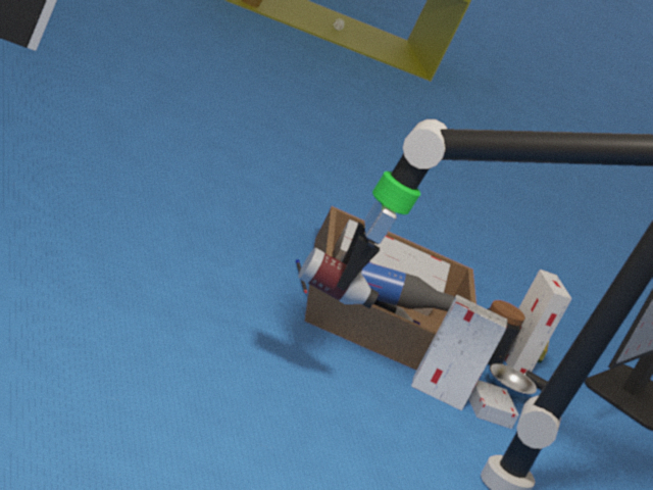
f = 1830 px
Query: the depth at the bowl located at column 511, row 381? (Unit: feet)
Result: 10.8 feet
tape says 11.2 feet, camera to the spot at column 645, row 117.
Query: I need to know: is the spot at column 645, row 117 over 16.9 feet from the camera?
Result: no
